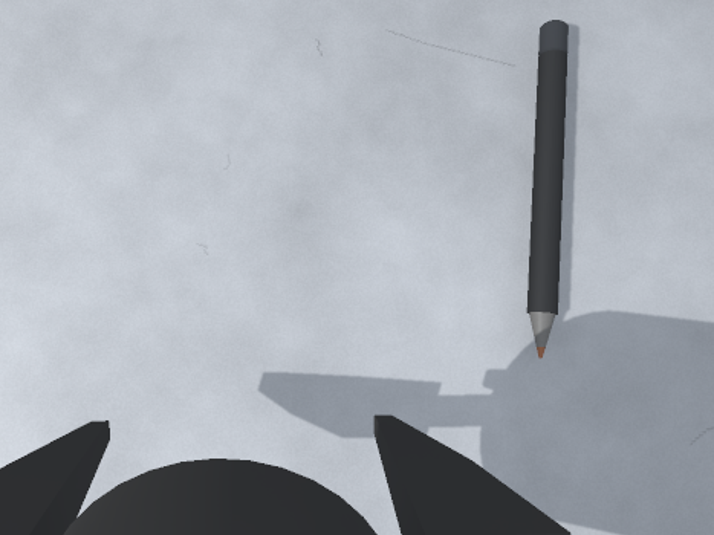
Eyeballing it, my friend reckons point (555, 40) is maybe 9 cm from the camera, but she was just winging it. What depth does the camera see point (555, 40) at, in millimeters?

about 246 millimeters

